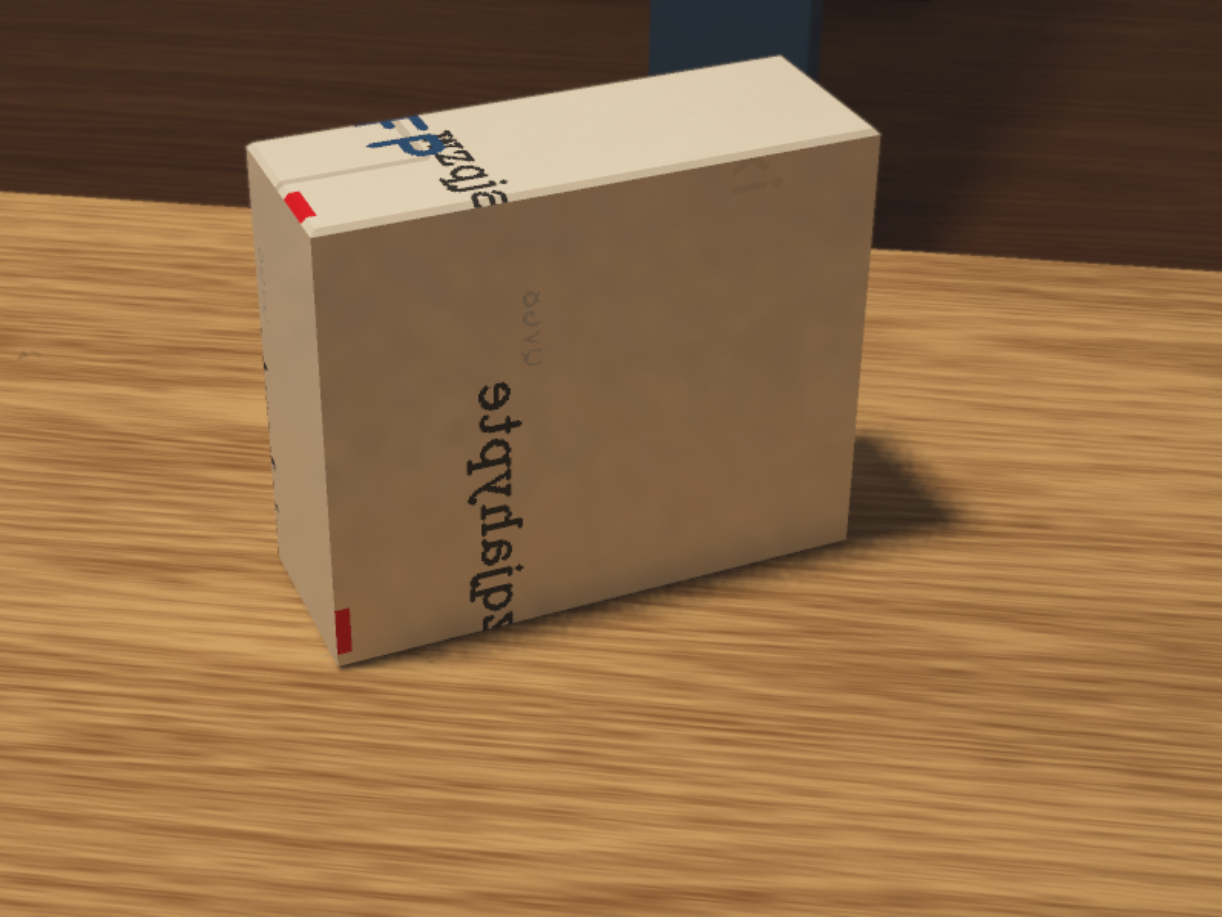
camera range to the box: 30.8 cm
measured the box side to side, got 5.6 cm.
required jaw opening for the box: 5.6 cm
